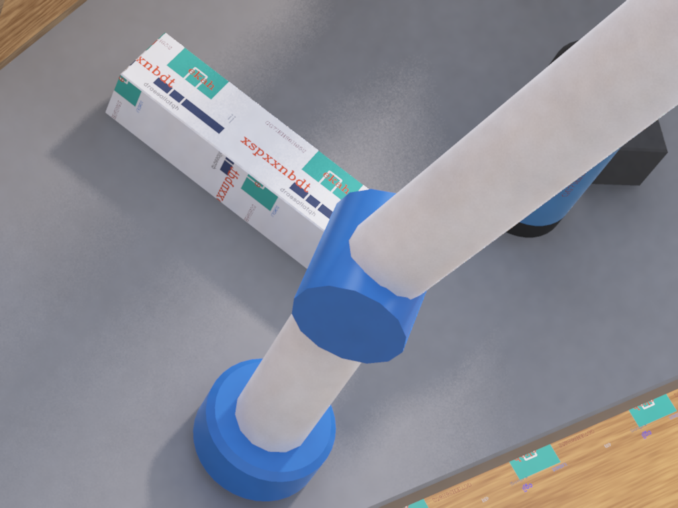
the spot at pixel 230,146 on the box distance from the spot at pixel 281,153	1.2 in
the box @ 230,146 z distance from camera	42.3 in
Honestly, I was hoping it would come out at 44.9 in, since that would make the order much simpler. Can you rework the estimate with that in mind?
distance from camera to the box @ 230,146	42.3 in
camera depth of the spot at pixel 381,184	45.2 in
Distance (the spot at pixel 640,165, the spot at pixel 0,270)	16.7 in
